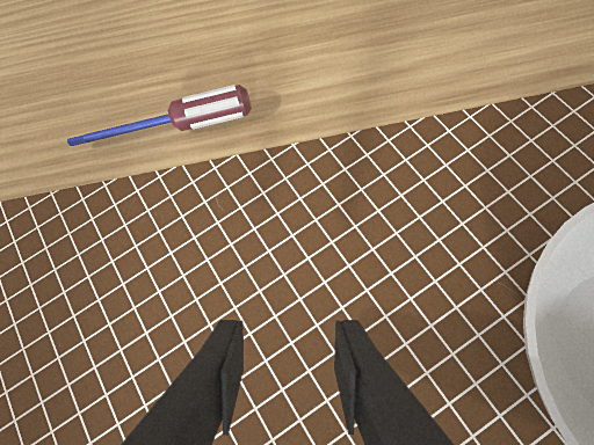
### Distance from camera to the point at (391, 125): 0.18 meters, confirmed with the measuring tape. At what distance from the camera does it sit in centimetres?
18 centimetres.

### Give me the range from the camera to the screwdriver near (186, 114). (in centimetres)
17.6 centimetres.

